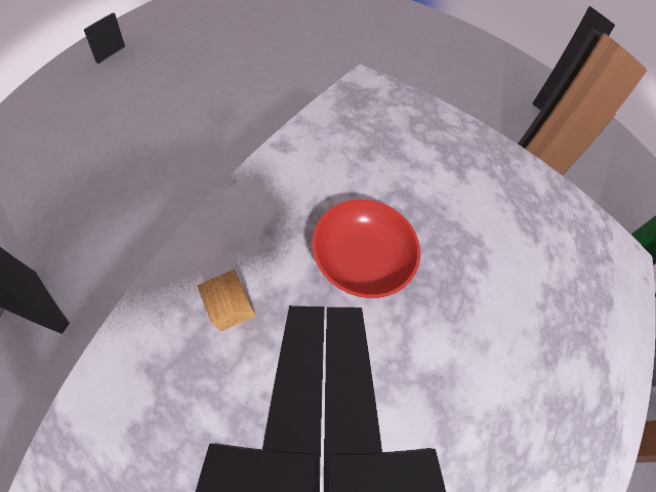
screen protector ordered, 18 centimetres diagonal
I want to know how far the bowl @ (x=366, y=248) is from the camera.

28 centimetres

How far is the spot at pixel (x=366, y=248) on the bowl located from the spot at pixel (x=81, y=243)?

160 centimetres

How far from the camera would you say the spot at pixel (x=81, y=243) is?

121 centimetres

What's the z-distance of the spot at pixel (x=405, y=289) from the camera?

27 centimetres

